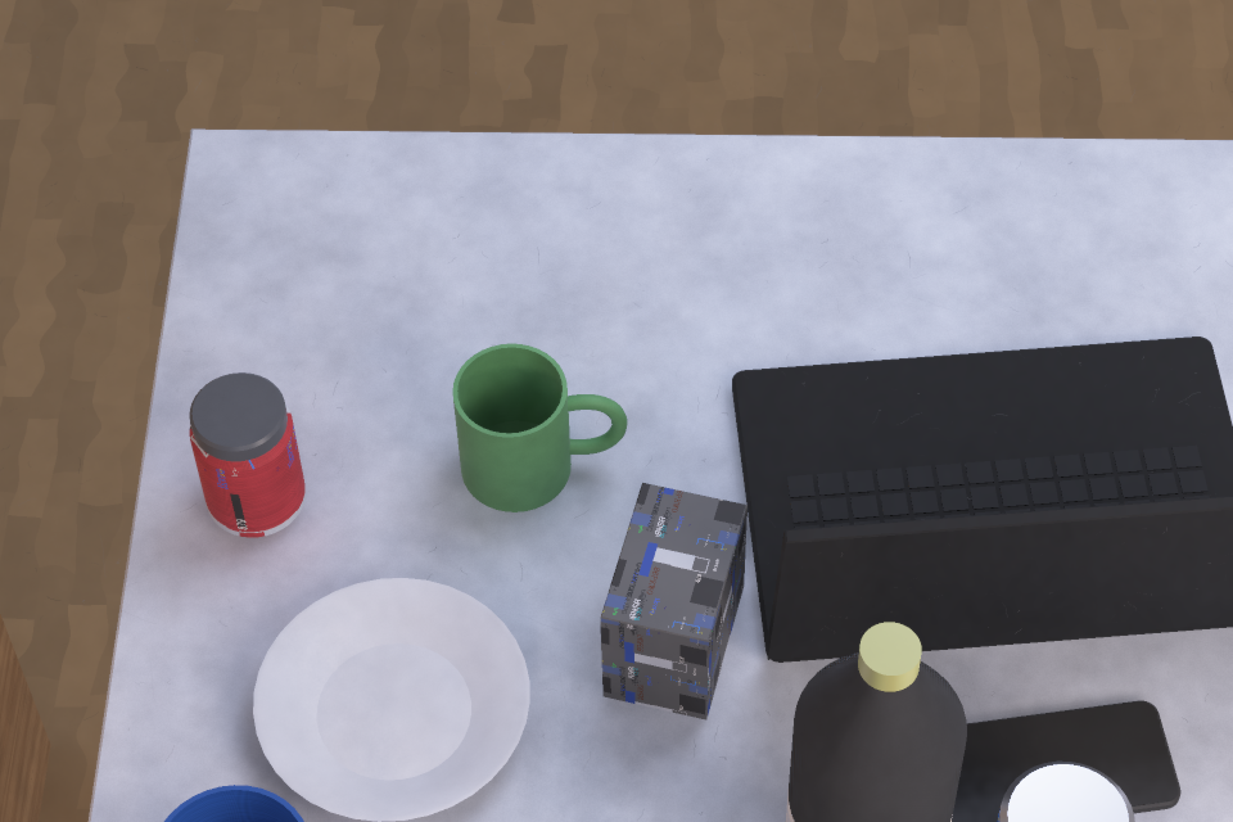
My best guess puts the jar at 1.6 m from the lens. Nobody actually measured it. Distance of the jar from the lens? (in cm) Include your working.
True size ~ 6.2 cm
Opposite edges: (196, 465), (297, 444)
Apparent size = sqrt((297 - 196)**2 + (465 - 444)**2) = 103 px
Focal length ~ 2780 px
Distance from the camera = focal length * true size / apparent size = 2780 * 6.2 / 103 = 167.3 cm
